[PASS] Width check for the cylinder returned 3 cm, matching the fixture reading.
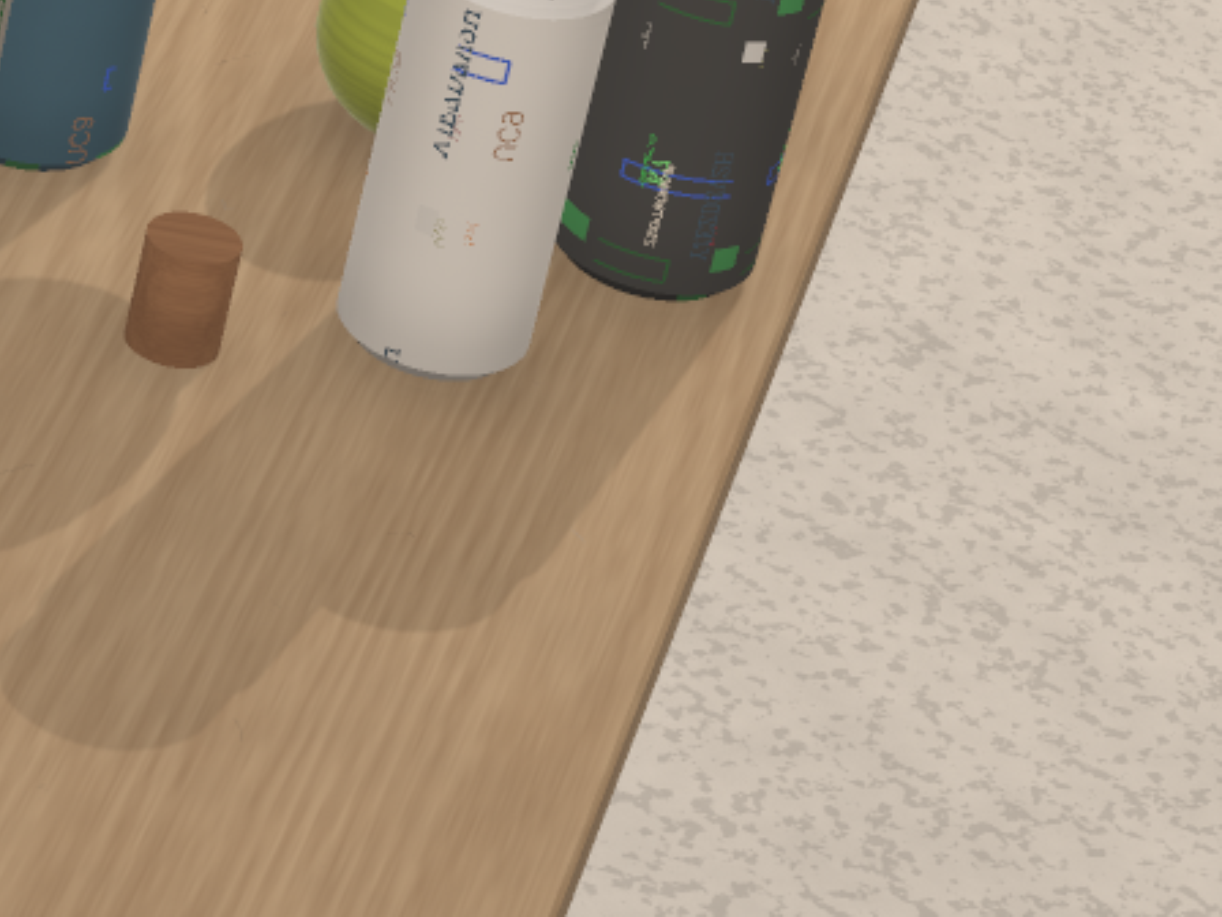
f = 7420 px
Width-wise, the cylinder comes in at 3 cm.
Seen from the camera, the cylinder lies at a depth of 232 cm.
